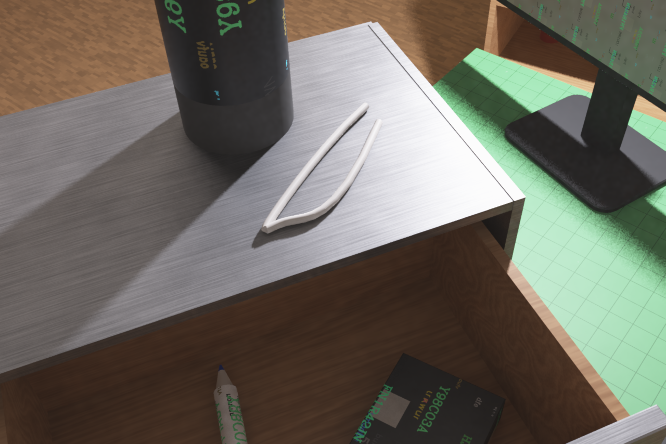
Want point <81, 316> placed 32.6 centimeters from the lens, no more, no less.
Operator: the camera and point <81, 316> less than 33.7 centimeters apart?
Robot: no
